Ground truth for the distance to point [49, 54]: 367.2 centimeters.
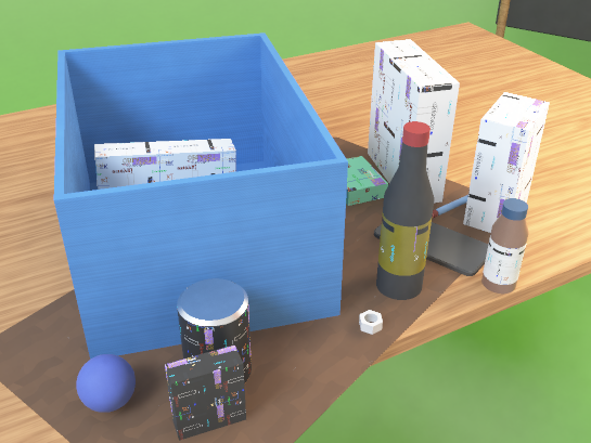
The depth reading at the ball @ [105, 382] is 71.6 centimeters.
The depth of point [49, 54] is 367.2 centimeters.
